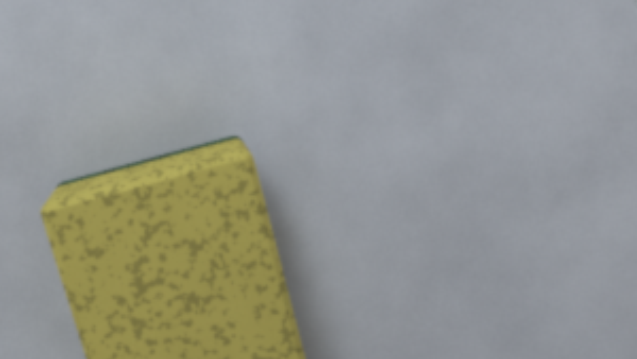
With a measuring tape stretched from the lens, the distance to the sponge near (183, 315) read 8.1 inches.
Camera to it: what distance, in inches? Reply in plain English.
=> In camera coordinates, the sponge near (183, 315) has a depth of 8.1 inches.
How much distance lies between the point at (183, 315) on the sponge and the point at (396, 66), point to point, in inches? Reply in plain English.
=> As the crow flies, the point at (183, 315) on the sponge to the point at (396, 66) is 3.9 inches.
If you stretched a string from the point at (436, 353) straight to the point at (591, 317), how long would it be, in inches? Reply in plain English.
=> The segment joining the point at (436, 353) and the point at (591, 317) has a length of 2.1 inches.
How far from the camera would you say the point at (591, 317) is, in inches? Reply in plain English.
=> The distance from the camera to the point at (591, 317) is 10.4 inches.
